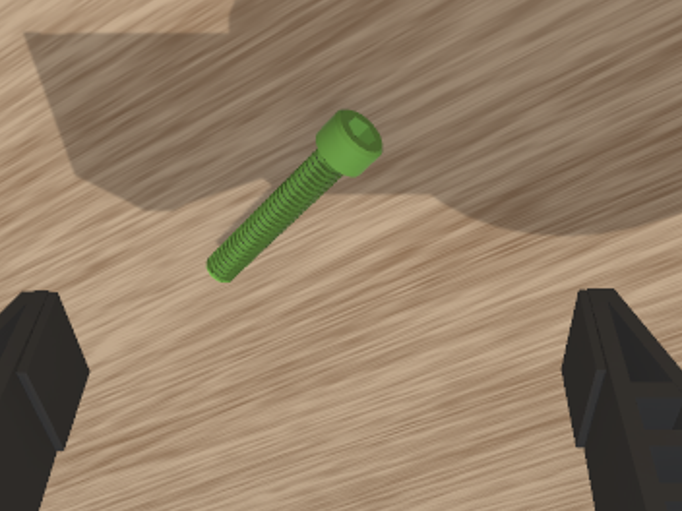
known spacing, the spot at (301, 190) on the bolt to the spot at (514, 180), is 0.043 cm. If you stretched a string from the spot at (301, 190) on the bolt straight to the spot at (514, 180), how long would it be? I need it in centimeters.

Roughly 3.6 cm. The 0.043 cm figure must have the wrong number or unit.

